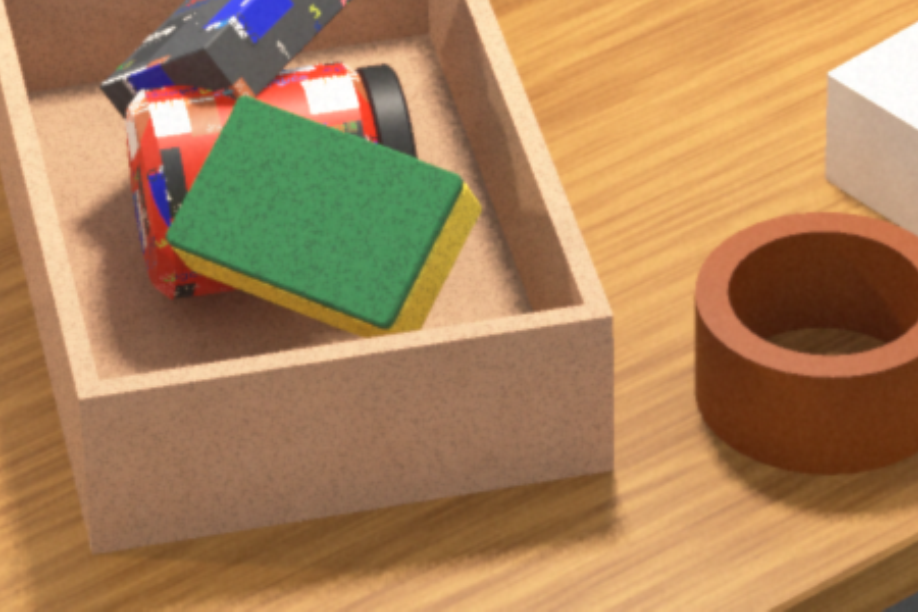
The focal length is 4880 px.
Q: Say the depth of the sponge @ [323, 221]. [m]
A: Approximately 1.84 meters.
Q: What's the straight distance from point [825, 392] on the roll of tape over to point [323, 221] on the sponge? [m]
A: Approximately 0.2 meters.
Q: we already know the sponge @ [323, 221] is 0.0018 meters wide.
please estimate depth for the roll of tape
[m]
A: Approximately 1.82 meters.
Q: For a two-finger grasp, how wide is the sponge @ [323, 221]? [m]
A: That 0.0018 meters doesn't fit this picture. I'd estimate 0.07 meters.
